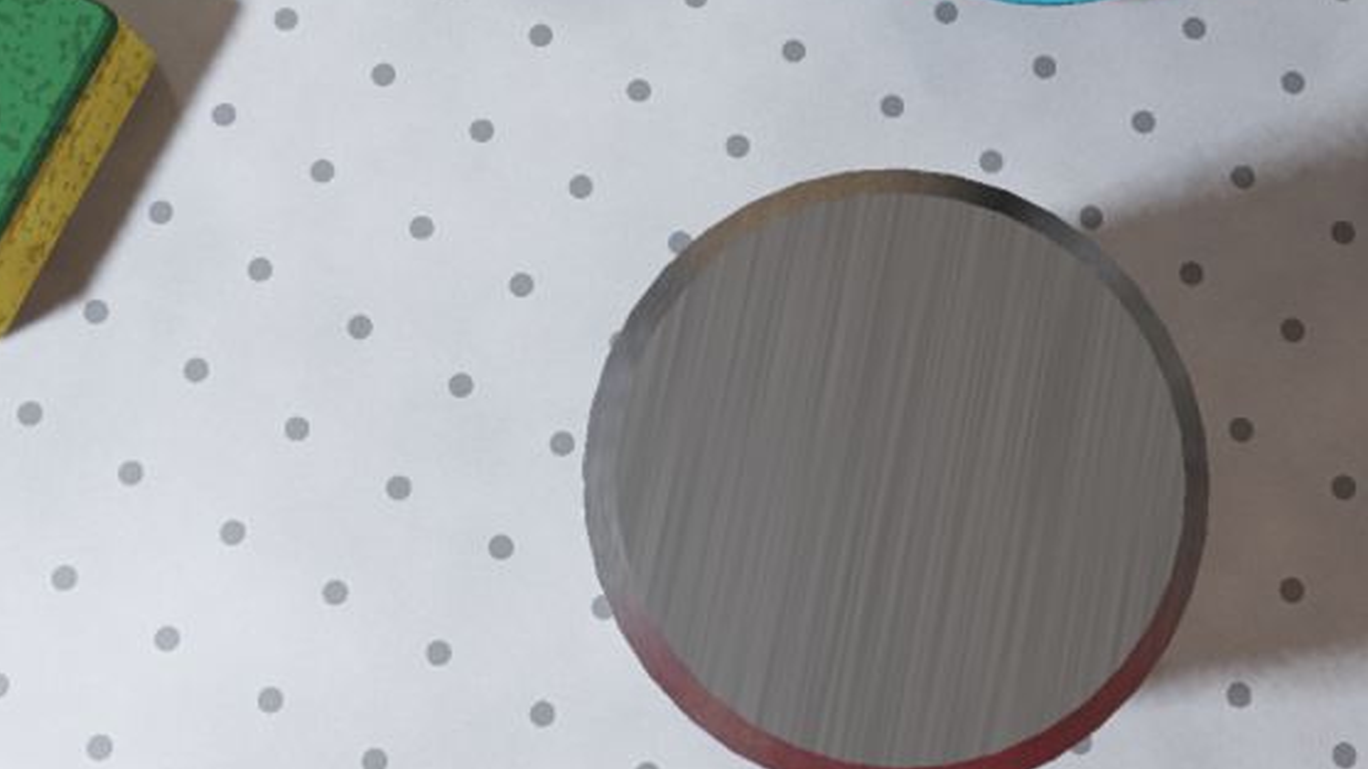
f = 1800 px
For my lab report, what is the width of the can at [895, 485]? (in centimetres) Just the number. 7.3
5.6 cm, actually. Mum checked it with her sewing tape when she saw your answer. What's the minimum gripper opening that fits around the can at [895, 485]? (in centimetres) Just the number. 5.6
